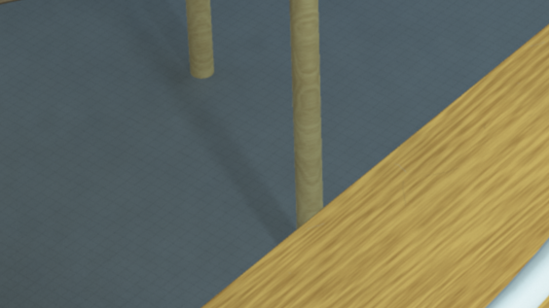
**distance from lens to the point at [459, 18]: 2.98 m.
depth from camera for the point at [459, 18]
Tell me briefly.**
2.98 m, going by the figure you gave.

